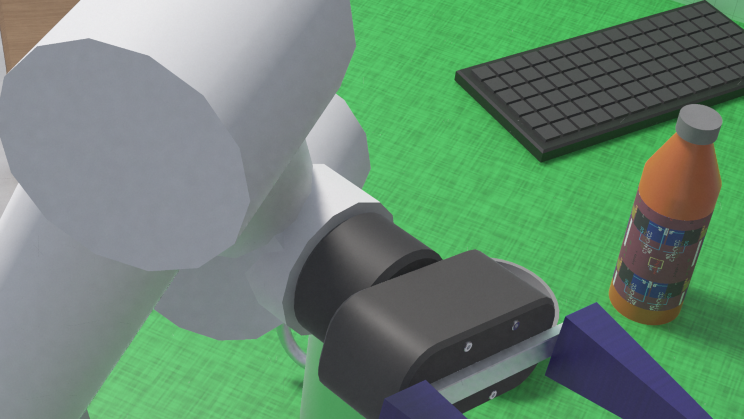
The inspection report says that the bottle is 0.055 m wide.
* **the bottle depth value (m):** 1.062
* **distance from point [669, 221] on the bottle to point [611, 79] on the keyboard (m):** 0.305
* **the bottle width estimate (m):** 0.055
